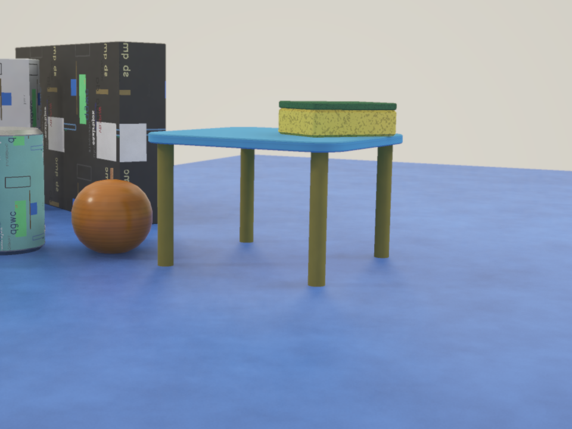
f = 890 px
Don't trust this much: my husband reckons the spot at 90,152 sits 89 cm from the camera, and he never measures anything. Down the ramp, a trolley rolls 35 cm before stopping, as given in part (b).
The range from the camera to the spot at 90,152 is 100 cm.
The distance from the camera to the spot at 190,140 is 71 cm.
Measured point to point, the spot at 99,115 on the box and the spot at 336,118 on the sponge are 35 cm apart.
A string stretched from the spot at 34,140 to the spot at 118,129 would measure 16 cm.
